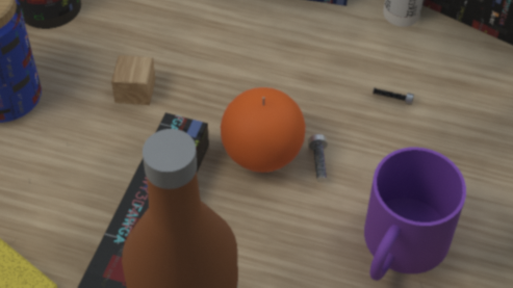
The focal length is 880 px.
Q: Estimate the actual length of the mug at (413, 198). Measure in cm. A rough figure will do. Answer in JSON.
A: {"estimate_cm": 11}
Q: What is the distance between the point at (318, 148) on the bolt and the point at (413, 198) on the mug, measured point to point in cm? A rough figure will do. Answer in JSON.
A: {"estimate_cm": 10}
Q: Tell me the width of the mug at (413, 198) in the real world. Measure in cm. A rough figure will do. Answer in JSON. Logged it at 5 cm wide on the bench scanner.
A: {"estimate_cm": 5}
